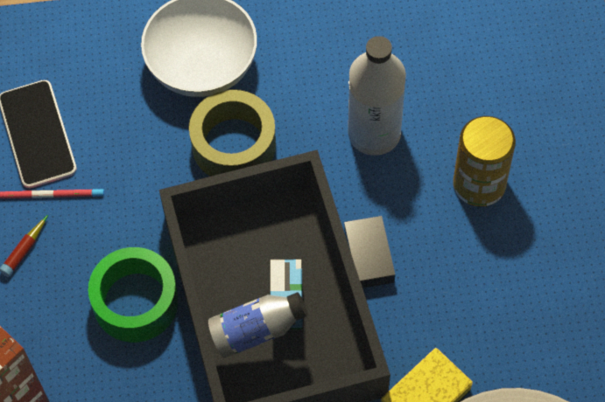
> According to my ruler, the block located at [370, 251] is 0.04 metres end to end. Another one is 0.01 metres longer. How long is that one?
0.05 metres
